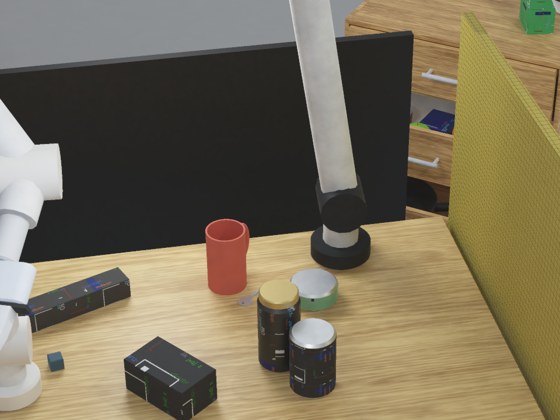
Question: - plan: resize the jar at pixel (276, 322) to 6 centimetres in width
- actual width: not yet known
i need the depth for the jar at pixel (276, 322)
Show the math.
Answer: Real size ≈ 5.6 cm
Endpoints: (258, 325), (292, 325)
Size in pixels = 292 - 258 = 34 px
Focal length ≈ 1390 px
Distance from the camera = focal length · real size / size in pixels = 1390 · 5.6 / 34 = 228.9 cm
